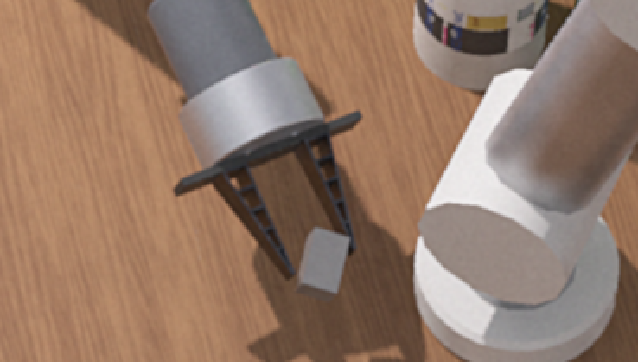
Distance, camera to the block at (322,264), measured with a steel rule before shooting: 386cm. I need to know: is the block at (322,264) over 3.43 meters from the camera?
yep
